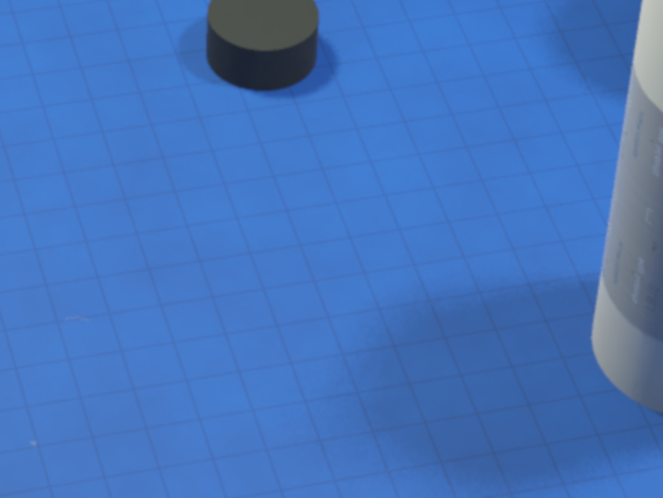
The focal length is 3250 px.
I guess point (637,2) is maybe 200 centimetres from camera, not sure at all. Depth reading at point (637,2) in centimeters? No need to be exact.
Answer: Approximately 155 centimetres.
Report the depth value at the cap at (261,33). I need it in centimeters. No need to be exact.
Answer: Approximately 148 centimetres.
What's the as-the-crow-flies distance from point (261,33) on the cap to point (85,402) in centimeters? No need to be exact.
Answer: Approximately 22 centimetres.
